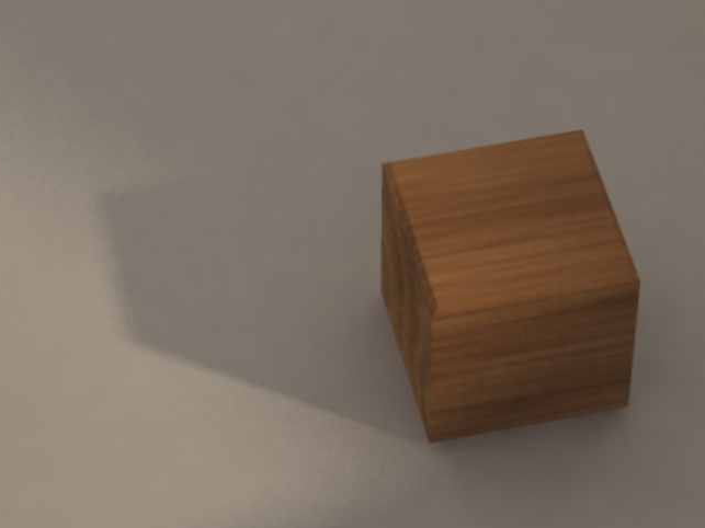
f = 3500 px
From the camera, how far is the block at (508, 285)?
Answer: Somewhere near 44.8 cm.
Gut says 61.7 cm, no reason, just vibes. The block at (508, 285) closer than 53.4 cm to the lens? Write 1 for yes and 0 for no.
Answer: 1
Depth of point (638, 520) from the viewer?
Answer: I'd say 45.8 cm.
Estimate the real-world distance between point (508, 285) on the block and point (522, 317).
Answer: ~0.5 cm
